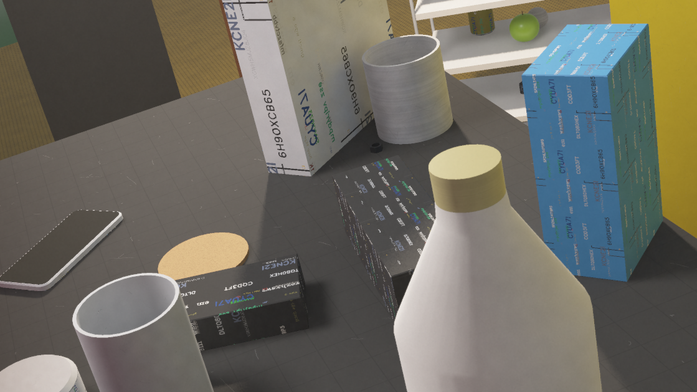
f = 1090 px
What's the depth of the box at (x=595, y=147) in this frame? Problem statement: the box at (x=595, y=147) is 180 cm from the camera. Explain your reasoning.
Distance = 180.0 cm (from the question)
So the depth is 180.0 cm.
